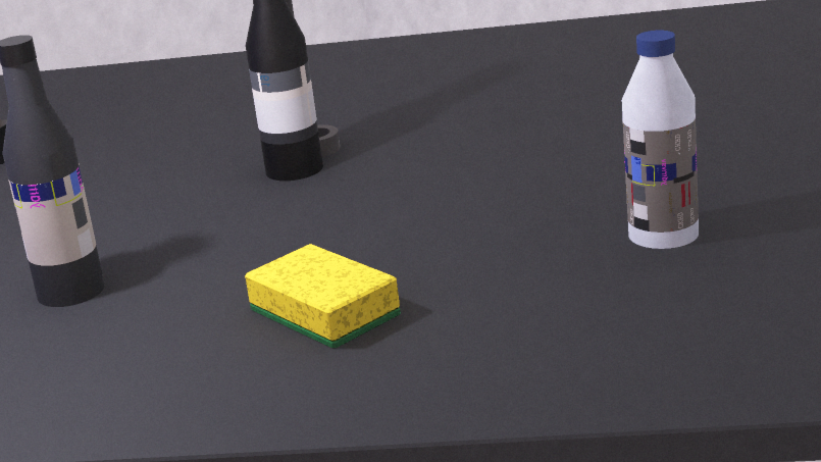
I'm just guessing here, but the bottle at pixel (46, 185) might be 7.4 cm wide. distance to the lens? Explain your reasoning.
True size ≈ 5.9 cm
Edge pixels: (8, 178), (78, 162)
Apparent size = √((78 − 8)² + (178 − 162)²) = 72 px
Focal length ≈ 1360 px
Distance from the camera = focal length × true size / apparent size = 1360 × 5.9 / 72 = 111.4 cm
